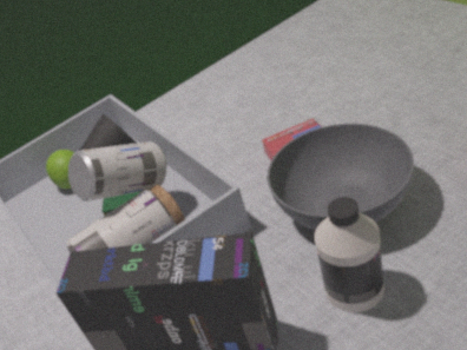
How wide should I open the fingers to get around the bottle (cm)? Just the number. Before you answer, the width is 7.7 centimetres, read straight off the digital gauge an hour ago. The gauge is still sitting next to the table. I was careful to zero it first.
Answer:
7.7
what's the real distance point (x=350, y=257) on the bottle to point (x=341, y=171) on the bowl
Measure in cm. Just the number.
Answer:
29.9
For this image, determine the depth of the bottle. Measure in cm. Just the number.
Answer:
73
